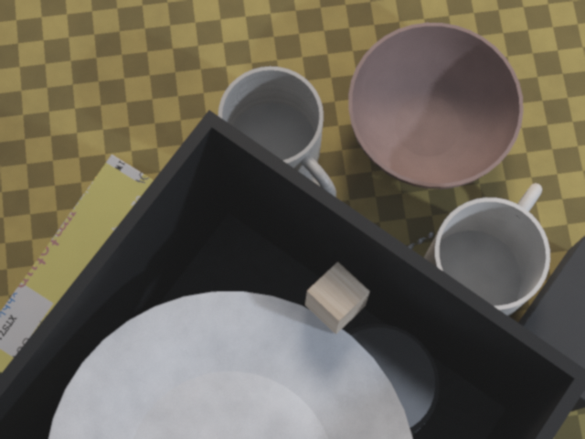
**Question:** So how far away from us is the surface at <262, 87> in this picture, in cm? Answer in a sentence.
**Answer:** In camera coordinates, the surface at <262, 87> has a depth of 91.1 cm.

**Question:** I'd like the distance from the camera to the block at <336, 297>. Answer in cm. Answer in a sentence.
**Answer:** Relative to the camera, the block at <336, 297> sits at a depth of 72 cm.

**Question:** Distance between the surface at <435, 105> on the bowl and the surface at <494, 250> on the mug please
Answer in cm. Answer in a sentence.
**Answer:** The 3D distance between the surface at <435, 105> on the bowl and the surface at <494, 250> on the mug comes to 13.8 cm.

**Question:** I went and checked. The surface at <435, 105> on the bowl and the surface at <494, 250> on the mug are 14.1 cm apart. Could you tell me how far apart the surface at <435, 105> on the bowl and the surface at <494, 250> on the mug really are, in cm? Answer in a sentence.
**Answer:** From the surface at <435, 105> on the bowl to the surface at <494, 250> on the mug it is 14.1 cm.

